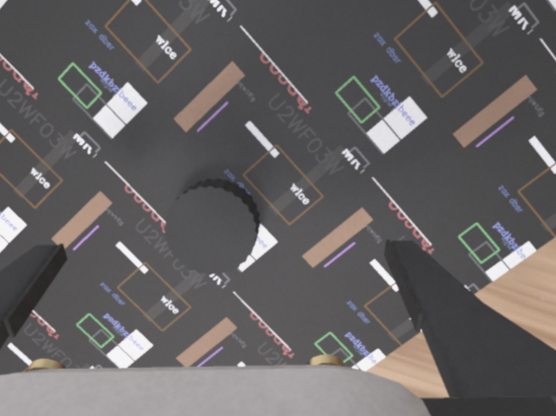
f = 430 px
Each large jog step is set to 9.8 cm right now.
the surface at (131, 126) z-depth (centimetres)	13.6
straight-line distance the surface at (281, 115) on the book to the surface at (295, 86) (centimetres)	1
